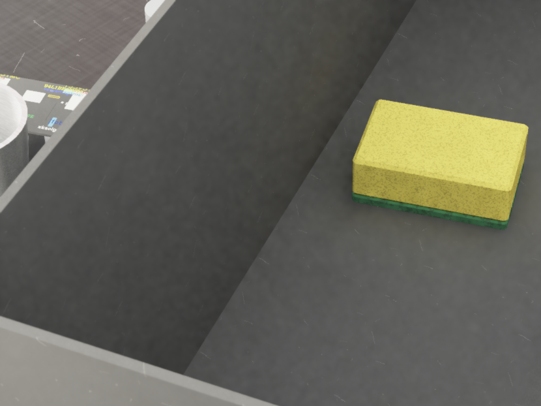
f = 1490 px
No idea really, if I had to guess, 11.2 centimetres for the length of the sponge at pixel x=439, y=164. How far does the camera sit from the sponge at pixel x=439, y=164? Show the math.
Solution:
Physical span ~ 9.3 cm
Edges: (357, 147), (519, 178)
Apparent span = sqrt((519 - 357)**2 + (178 - 147)**2) = 165 px
Depth = focal length * physical span / apparent span = 1490 * 9.3 / 165 = 84.0 cm
